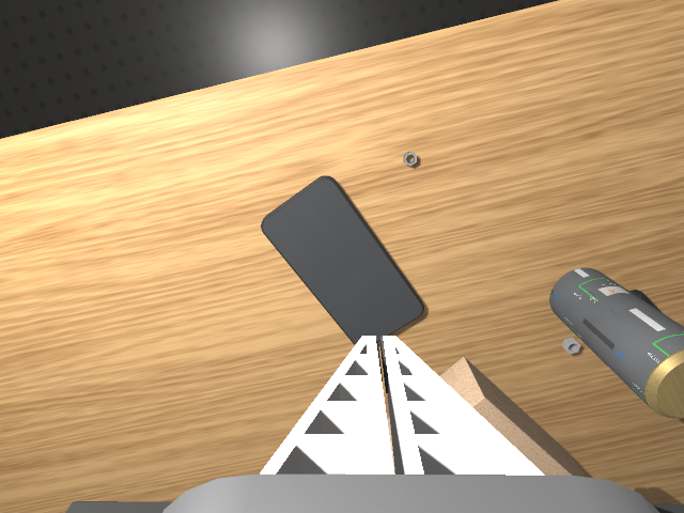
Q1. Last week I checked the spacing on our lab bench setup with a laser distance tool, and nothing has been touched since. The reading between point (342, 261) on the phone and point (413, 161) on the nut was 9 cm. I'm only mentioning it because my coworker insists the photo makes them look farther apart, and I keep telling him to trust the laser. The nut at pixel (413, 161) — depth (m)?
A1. 0.307

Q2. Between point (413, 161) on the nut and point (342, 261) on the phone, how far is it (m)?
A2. 0.09

